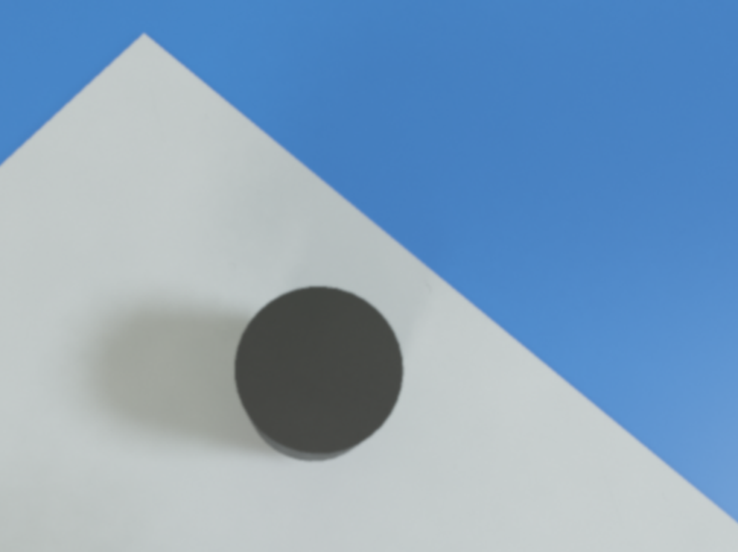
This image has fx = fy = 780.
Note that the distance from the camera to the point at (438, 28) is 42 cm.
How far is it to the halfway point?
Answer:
That comes to 21 cm.
